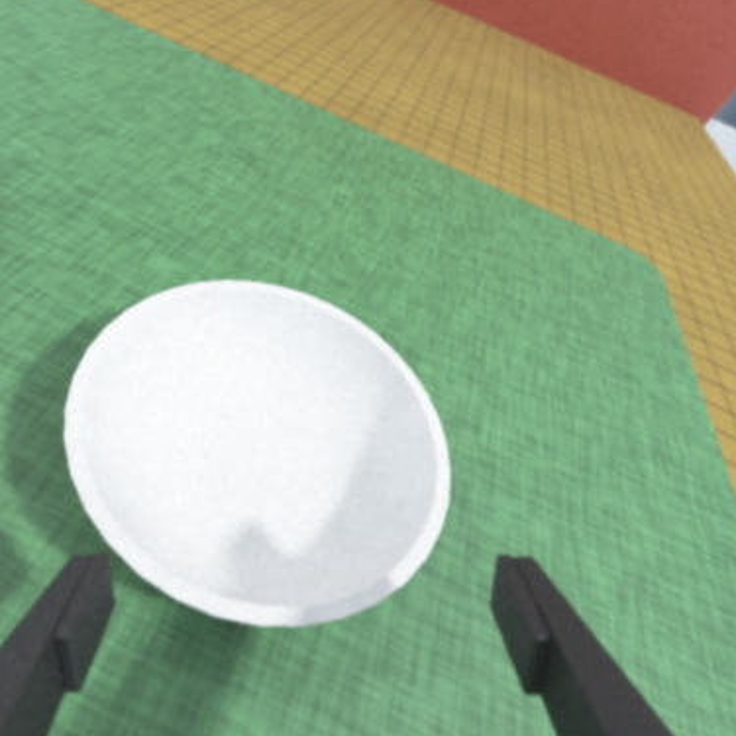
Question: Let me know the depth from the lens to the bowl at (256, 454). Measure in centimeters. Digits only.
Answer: 14.2

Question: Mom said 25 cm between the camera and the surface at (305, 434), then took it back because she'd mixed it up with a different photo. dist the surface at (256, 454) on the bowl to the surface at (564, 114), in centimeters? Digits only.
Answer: 44.3

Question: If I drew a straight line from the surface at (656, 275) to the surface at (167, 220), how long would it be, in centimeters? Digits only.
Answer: 26

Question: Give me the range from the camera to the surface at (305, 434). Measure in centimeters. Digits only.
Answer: 15.2

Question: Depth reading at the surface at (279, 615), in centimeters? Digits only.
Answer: 9.9

